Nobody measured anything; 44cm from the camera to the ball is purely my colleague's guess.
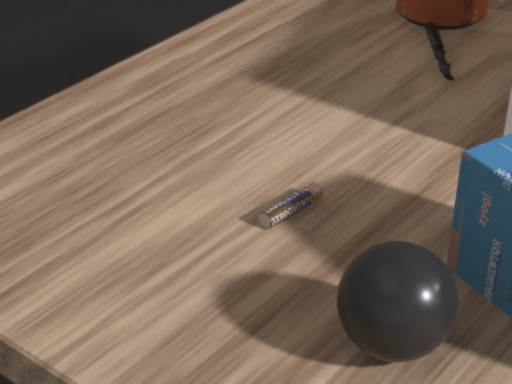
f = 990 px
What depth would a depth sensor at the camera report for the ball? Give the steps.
Physical size ≈ 5.5 cm
Endpoints: (337, 301), (458, 301)
Size in pixels = 458 - 337 = 121 px
Distance = focal length * physical size / size in pixels = 990 * 5.5 / 121 = 45.0 cm
